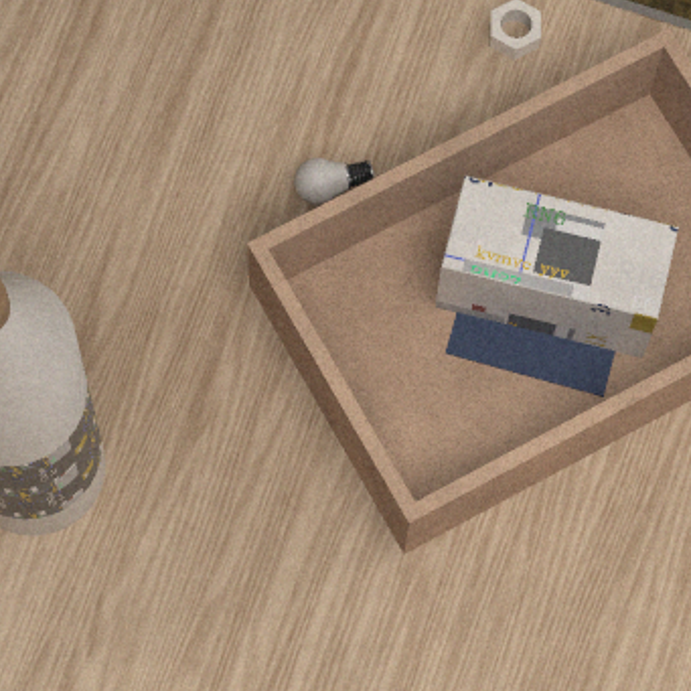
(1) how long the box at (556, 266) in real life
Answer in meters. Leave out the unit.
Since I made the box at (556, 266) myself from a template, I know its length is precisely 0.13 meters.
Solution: 0.13
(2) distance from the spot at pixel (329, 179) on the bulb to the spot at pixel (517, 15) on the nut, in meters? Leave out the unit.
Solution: 0.17
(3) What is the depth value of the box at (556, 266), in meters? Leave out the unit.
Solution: 1.57
